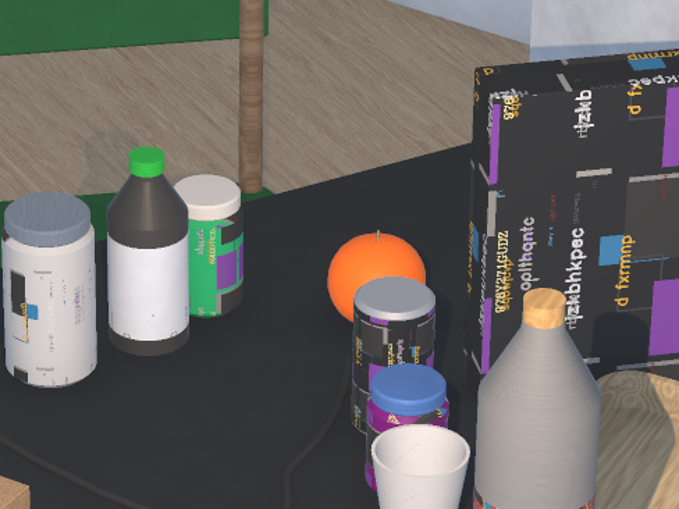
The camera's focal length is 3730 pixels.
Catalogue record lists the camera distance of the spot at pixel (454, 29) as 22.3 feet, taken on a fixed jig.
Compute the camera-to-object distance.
22.3 feet.
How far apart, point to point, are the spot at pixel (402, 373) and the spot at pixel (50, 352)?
1.2 feet.
